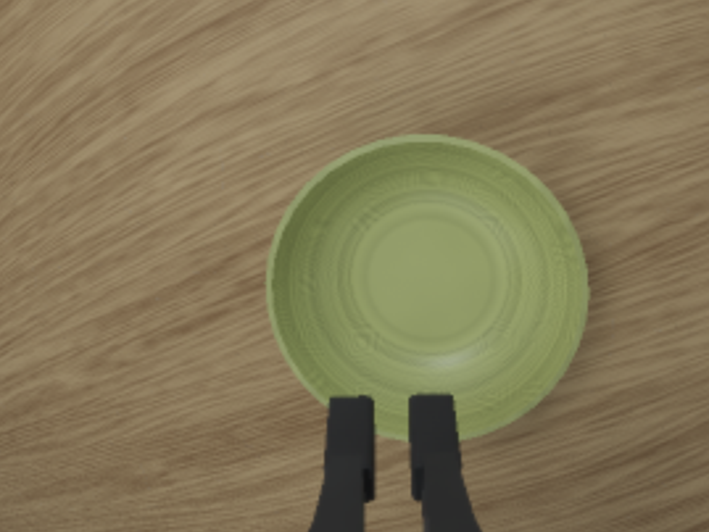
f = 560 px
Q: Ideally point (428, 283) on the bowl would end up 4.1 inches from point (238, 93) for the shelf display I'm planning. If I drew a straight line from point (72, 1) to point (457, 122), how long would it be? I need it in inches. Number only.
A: 9
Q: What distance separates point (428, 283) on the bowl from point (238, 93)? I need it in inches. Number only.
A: 5.3
